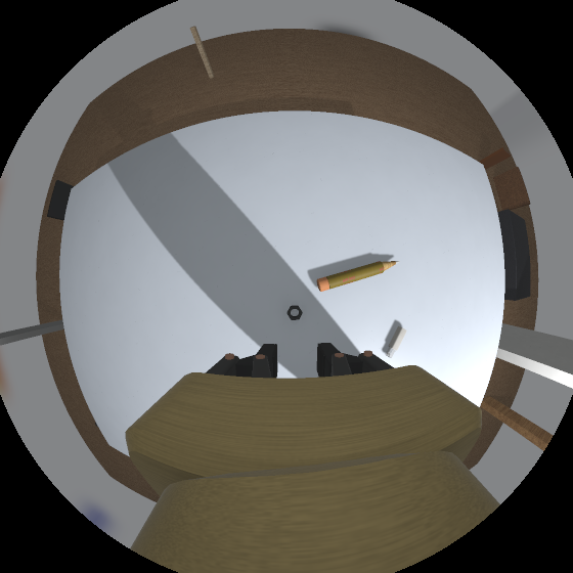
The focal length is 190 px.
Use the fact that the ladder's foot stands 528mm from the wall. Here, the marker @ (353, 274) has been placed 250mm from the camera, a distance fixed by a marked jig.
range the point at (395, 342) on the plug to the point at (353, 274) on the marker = 132mm
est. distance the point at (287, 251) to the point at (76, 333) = 601mm
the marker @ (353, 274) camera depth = 250mm
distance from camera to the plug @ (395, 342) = 258mm
